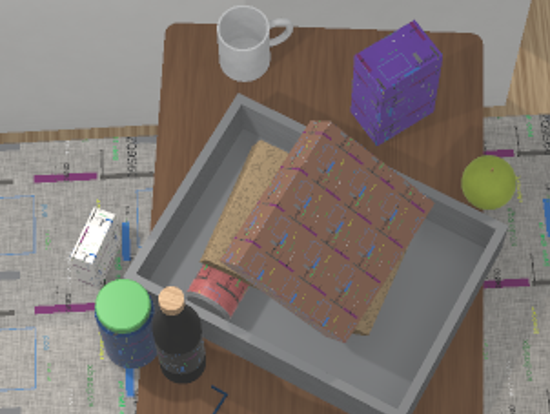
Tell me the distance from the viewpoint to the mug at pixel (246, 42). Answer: 2.4 m
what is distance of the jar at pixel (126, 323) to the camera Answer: 2.08 m
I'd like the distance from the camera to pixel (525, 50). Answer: 3.17 m
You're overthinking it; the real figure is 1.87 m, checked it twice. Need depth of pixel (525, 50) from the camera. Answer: 1.87 m
